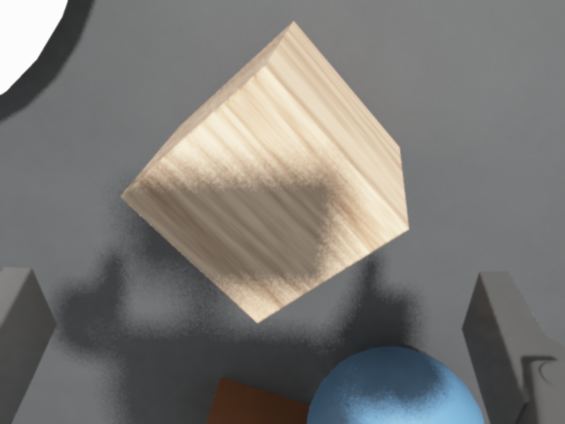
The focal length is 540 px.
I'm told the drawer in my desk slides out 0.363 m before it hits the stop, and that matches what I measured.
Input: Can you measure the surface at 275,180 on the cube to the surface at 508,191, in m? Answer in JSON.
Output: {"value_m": 0.1}
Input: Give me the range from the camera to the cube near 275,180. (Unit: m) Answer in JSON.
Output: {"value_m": 0.142}
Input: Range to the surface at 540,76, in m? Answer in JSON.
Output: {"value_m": 0.175}
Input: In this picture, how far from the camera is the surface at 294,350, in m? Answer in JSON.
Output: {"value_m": 0.251}
